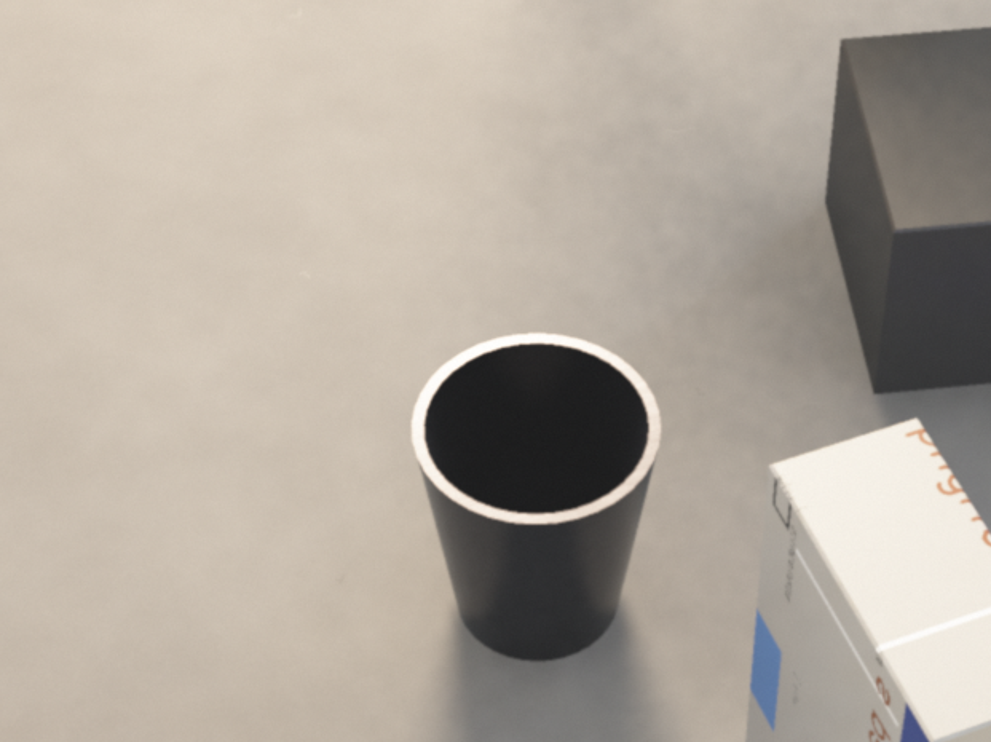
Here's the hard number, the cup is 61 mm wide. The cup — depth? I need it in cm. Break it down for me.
True size ~ 6.1 cm (given)
Opposite edges: (436, 523), (654, 465)
Size in pixels = sqrt((654 - 436)**2 + (523 - 465)**2) = 226 px
Focal length ~ 2990 px
Distance = focal length * true size / size in pixels = 2990 * 6.1 / 226 = 80.7 cm
